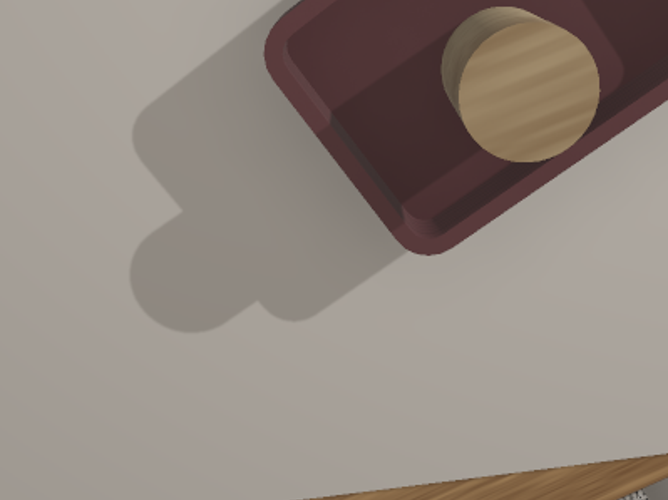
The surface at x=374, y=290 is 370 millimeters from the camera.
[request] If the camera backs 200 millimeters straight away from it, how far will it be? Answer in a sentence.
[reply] That comes to 570 millimeters.
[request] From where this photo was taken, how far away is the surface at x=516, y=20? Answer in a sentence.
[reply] It's 286 millimeters away.
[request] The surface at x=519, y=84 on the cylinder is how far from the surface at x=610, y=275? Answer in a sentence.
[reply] I get 113 millimeters.
